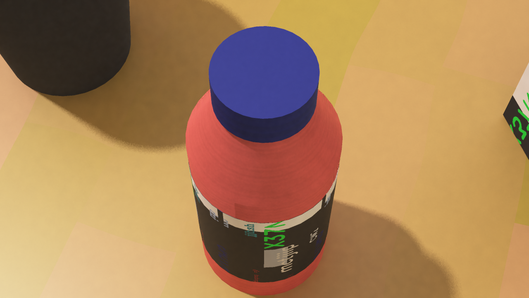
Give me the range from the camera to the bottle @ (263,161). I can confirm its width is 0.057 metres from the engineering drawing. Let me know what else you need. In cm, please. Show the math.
Real span: about 5.7 cm (your figure)
Edges: (190, 173), (341, 147)
Span in pixels = sqrt((341 - 190)^2 + (173 - 147)^2) = 153 px
Focal length: about 820 px
Depth = focal length * real span / span in pixels = 820 * 5.7 / 153 = 30.5 cm
